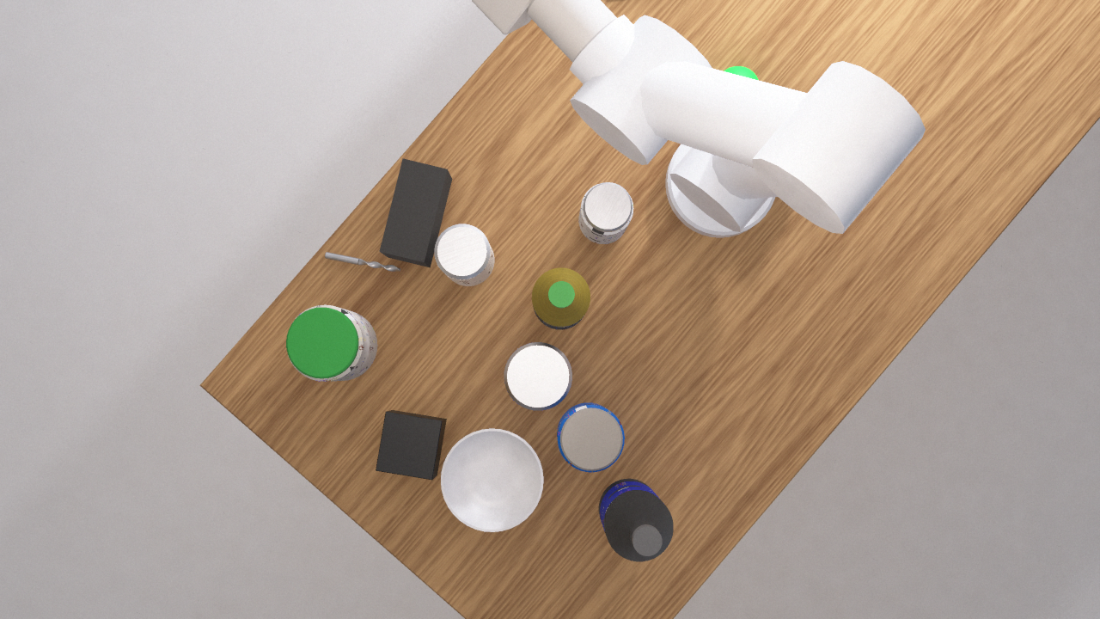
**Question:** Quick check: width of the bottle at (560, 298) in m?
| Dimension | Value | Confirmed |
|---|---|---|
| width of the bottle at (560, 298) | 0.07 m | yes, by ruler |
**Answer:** 0.07 m

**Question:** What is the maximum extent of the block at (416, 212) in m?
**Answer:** 0.13 m

